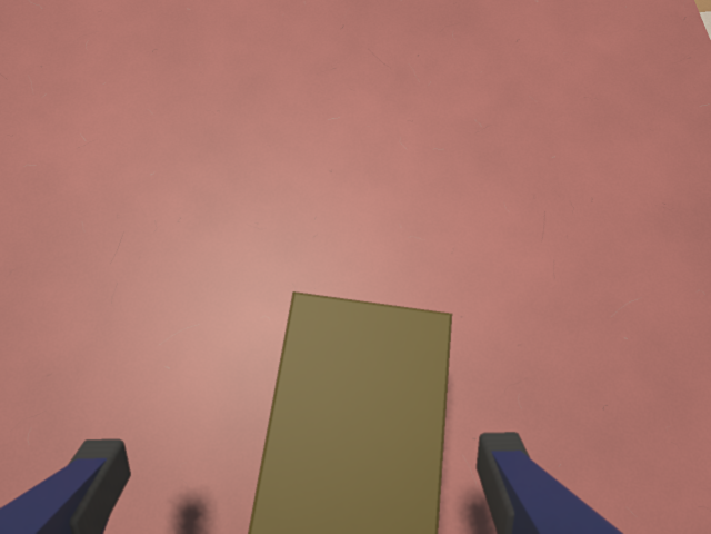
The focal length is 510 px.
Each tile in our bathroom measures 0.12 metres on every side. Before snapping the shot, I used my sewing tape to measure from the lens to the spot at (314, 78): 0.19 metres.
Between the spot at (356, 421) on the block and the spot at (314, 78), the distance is 0.13 metres.
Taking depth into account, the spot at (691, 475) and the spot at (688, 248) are 0.07 metres apart.
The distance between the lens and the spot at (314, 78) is 0.19 metres.
